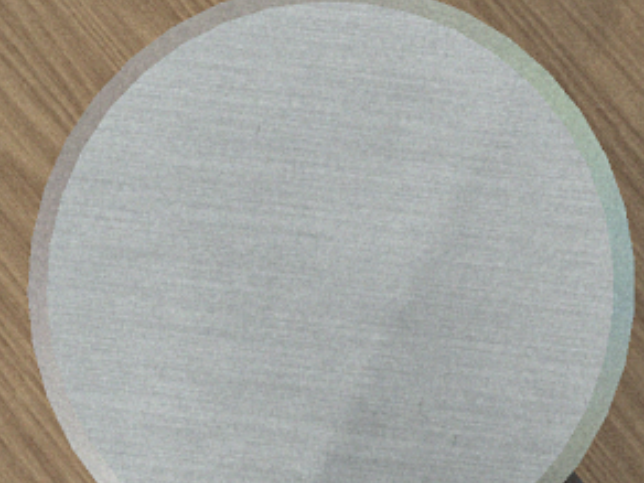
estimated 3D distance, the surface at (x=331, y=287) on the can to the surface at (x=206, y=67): 30 millimetres.
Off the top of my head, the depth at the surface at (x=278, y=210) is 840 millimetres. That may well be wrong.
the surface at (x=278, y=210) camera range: 85 millimetres.
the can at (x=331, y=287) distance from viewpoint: 84 millimetres.
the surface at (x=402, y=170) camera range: 84 millimetres.
